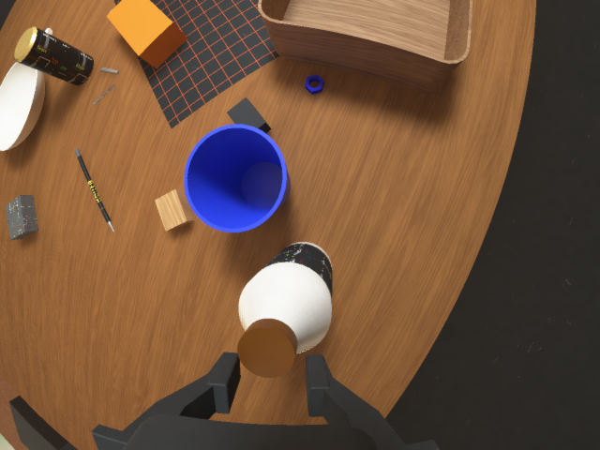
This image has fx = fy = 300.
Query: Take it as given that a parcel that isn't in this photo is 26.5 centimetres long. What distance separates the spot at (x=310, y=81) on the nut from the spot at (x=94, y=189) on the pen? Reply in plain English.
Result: Estimated: 32.7 centimetres.
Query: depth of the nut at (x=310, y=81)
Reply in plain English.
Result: It's about 31 centimetres away.
